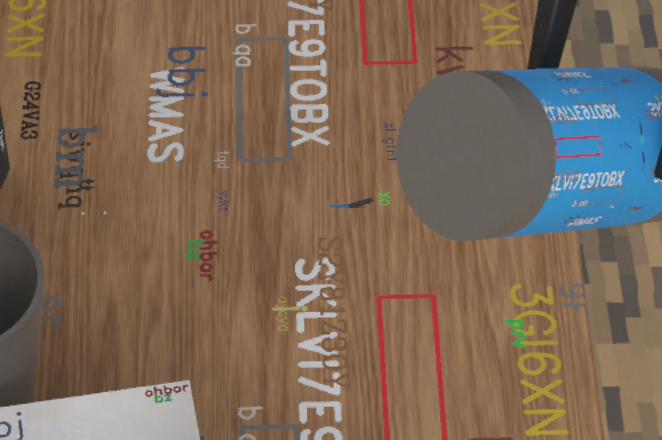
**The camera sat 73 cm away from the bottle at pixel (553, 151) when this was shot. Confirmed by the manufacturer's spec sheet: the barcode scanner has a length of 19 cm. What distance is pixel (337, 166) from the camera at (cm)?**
109.2cm from the camera.

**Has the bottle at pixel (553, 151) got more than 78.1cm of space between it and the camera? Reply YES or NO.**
NO.

